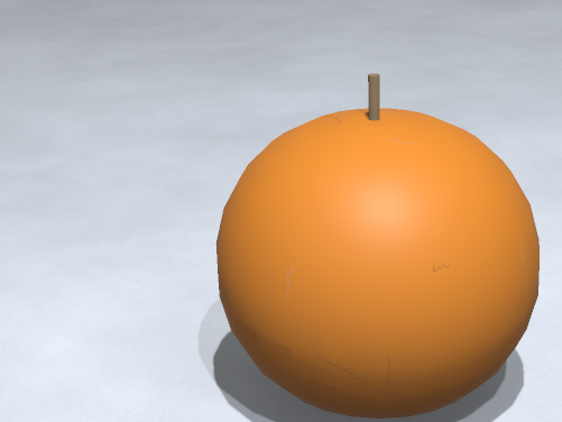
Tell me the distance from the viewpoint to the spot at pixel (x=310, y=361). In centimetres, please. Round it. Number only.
25

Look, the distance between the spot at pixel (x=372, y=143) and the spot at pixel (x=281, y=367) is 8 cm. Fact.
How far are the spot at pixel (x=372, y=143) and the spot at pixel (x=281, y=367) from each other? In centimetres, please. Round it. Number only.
8

